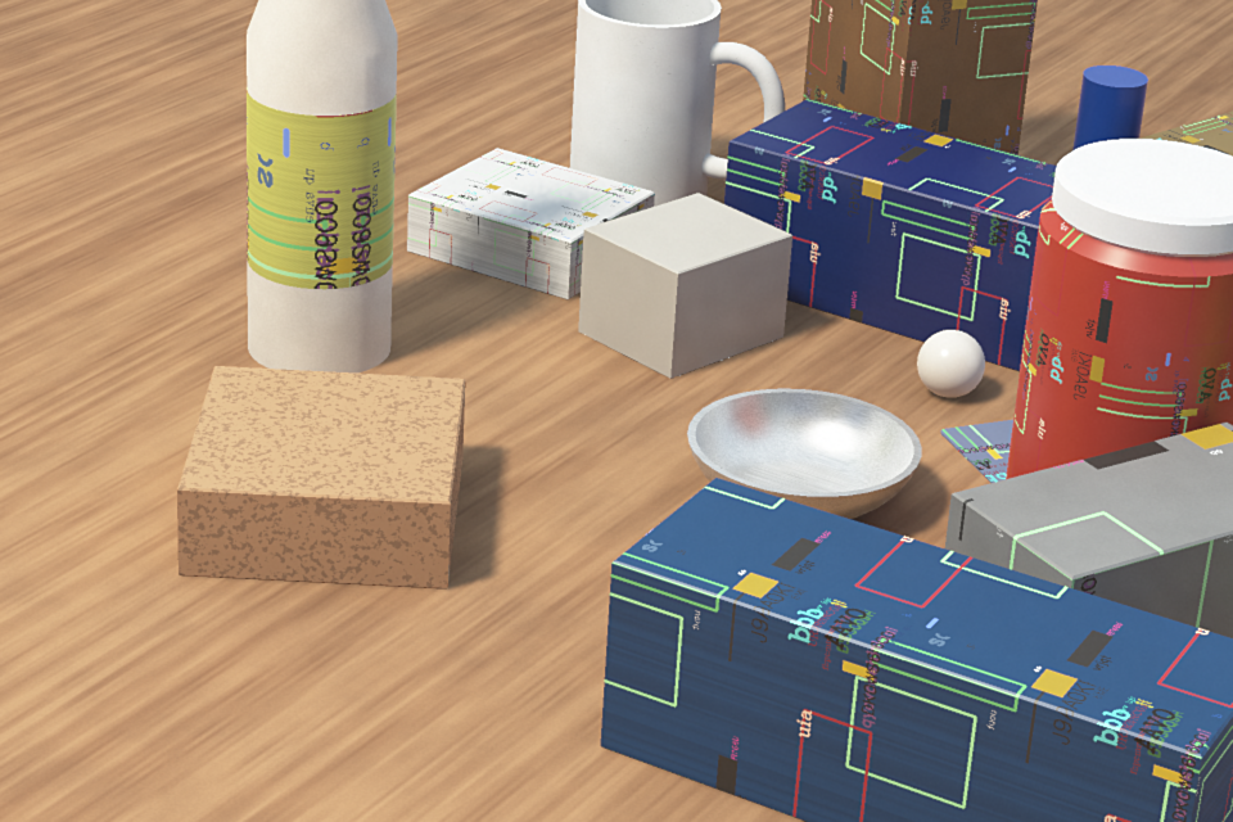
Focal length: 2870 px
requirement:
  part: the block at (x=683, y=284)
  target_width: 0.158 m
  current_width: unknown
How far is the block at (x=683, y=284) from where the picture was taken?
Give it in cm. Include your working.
Physical size ≈ 8.8 cm
Opposite edges: (581, 280), (786, 291)
Apparent size = sqrt((786 - 581)^2 + (291 - 280)^2) = 205 px
Distance = focal length * physical size / apparent size = 2870 * 8.8 / 205 = 123.2 cm
